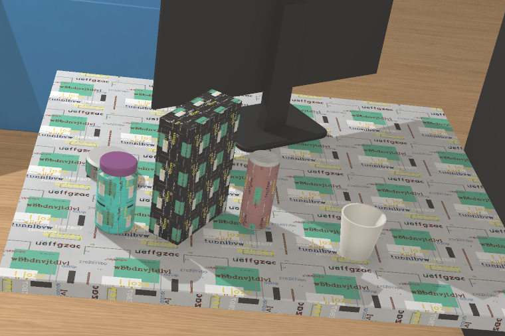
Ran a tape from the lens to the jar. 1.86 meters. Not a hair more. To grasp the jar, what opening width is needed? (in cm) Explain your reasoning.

Depth ≈ 186.0 cm (given)
Edge pixels: (96, 191), (136, 194)
Apparent size = √((136 - 96)² + (194 - 191)²) = 40 px
Focal length ≈ 920 px
True size = depth × apparent size / focal length = 186.0 × 40 / 920 = 8.1 cm
